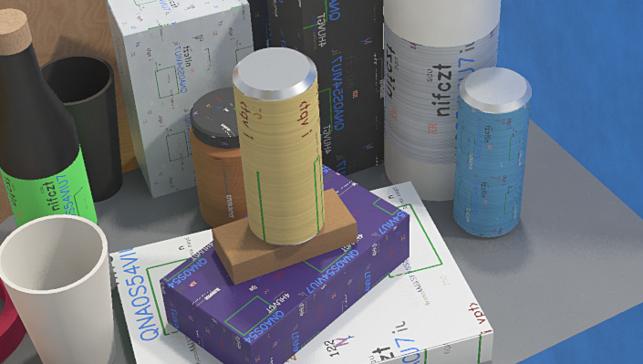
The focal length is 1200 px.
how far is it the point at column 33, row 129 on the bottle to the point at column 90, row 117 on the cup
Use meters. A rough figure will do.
0.11
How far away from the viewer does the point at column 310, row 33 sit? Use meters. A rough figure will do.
0.91
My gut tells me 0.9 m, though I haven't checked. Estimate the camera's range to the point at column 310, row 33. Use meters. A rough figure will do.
0.91
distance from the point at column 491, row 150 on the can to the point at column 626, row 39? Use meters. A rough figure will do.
0.36
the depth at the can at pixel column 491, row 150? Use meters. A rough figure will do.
0.89
